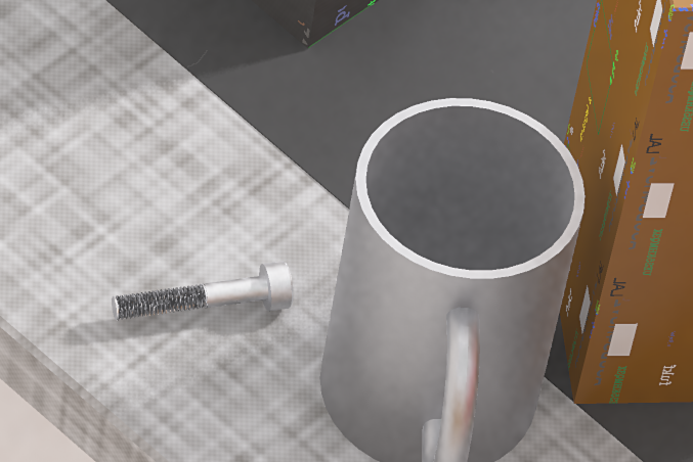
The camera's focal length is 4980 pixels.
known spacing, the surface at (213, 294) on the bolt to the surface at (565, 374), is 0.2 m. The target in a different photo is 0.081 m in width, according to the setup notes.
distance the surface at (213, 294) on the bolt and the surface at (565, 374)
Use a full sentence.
Measured point to point, the surface at (213, 294) on the bolt and the surface at (565, 374) are 0.2 m apart.
